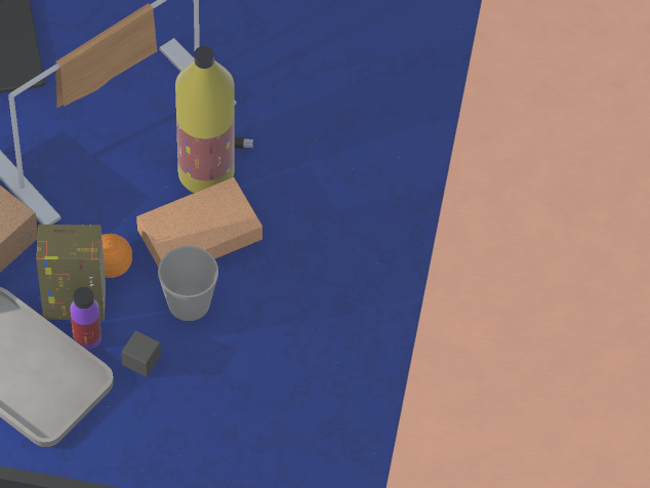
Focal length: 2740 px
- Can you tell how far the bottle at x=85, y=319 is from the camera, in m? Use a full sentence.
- Along the camera's viewing axis, the bottle at x=85, y=319 is 4.06 m out.
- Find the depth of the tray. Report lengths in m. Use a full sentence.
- The tray is at a depth of 4.11 m.
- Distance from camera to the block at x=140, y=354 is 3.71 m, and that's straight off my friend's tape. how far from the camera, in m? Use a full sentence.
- The depth at the block at x=140, y=354 is 3.71 m.
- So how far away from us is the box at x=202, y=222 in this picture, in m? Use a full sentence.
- The camera is separated from the box at x=202, y=222 by 3.82 m.
